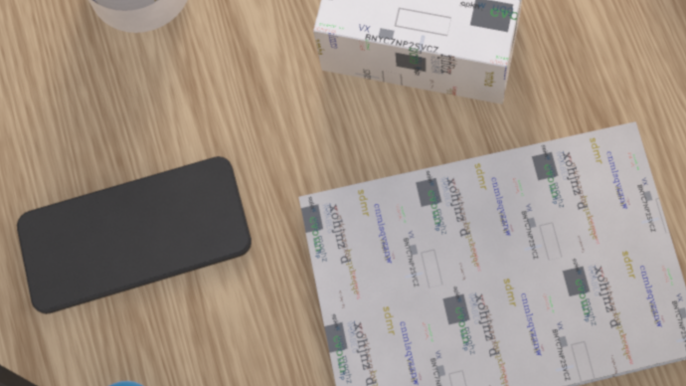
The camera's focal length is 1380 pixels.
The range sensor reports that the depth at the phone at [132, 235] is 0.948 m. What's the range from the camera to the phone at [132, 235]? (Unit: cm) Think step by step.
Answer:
Depth = 94.8 cm (given)
So the depth is 94.8 cm.
